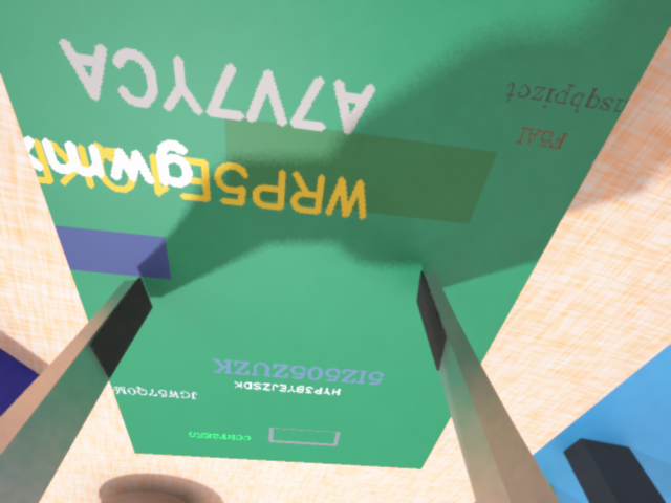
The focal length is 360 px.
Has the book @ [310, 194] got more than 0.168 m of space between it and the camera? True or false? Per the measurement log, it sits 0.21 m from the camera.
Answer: True.
